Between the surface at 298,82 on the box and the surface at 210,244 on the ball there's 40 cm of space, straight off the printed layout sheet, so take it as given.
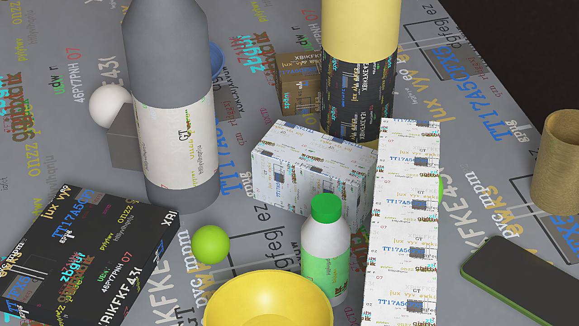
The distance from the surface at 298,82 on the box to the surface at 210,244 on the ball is 40 cm.
